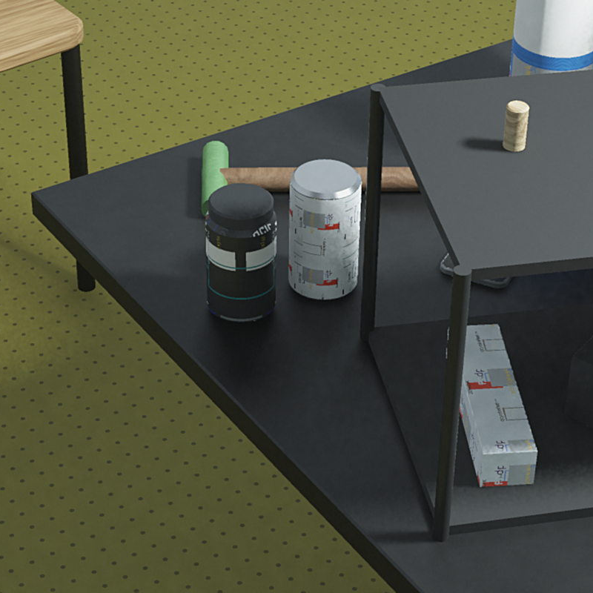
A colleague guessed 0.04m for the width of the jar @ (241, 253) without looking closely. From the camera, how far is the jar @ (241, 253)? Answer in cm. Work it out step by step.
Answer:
Physical size ≈ 6.3 cm
Opposite edges: (206, 253), (276, 253)
Size in the image = 276 − 206 = 70 px
Focal length ≈ 1790 px
Depth = focal length × physical size / size in the image = 1790 × 6.3 / 70 = 161.1 cm
